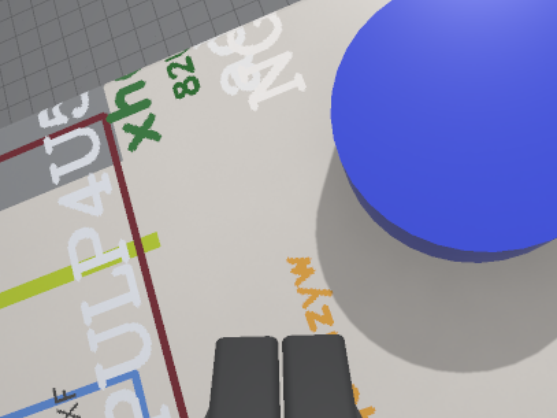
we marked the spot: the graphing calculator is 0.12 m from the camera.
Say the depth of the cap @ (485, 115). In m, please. 0.105m
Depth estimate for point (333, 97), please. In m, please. 0.112m
